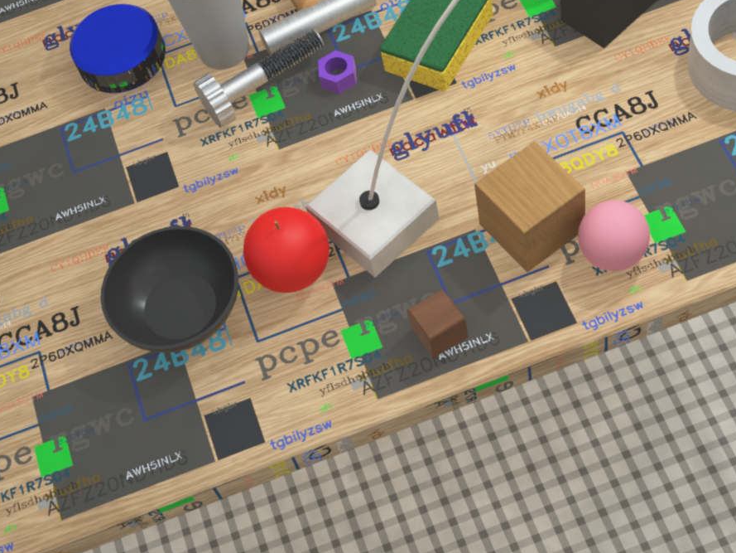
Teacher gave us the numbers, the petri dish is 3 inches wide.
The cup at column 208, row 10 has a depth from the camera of 47 inches.
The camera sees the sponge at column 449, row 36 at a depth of 48 inches.
